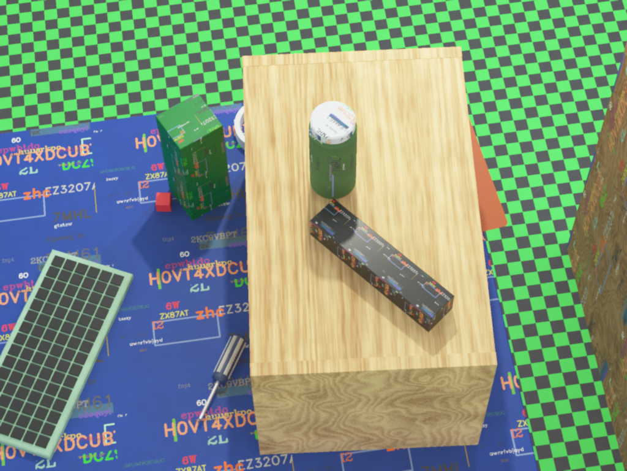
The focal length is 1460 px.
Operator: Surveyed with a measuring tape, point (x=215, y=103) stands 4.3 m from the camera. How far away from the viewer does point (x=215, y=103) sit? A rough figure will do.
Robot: You said it's 4.3 m.
